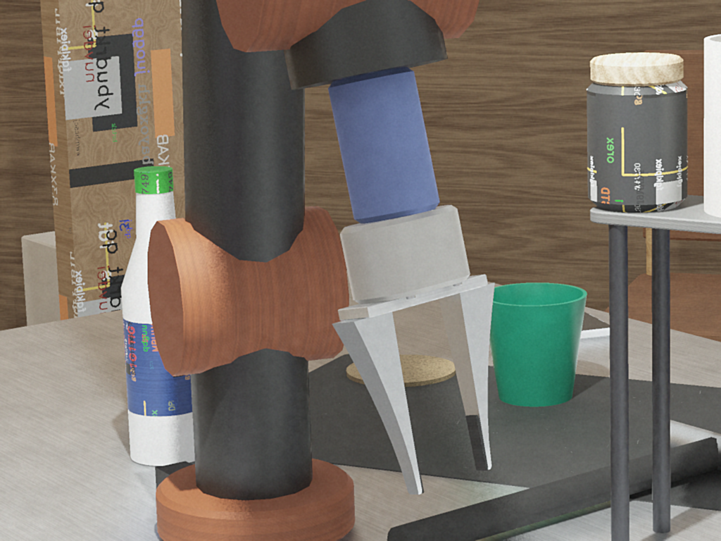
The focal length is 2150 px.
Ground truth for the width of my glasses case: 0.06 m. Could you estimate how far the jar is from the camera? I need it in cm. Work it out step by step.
Actual size ≈ 6.4 cm
Edge pixels: (587, 132), (686, 132)
Apparent size = 686 - 587 = 99 px
Distance from the camera = focal length · actual size / apparent size = 2150 · 6.4 / 99 = 139.0 cm
